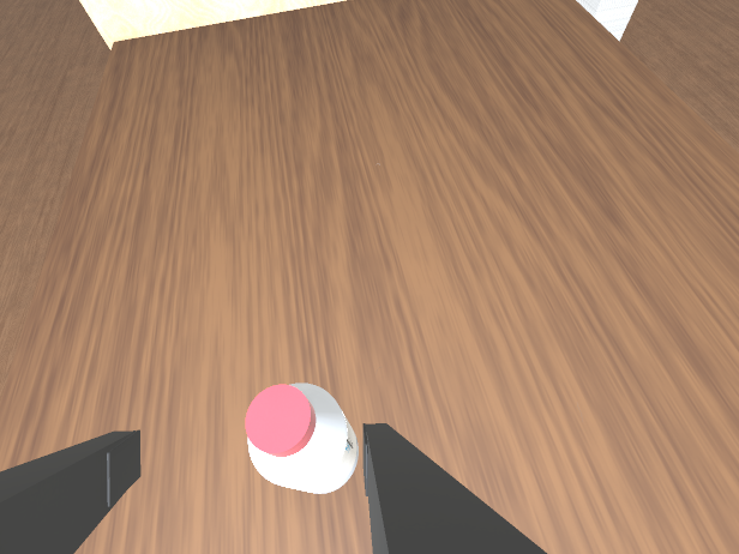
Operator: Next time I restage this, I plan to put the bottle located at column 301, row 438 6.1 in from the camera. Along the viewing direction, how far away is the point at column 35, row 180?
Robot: The camera is separated from the point at column 35, row 180 by 57.9 in.
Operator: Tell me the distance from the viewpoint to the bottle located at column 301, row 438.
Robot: Measured from the camera, the bottle located at column 301, row 438 is 6.6 in away.
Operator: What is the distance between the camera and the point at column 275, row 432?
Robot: Measured from the camera, the point at column 275, row 432 is 6.7 in away.
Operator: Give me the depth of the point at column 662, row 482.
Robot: The point at column 662, row 482 sits 9.8 in from the camera.
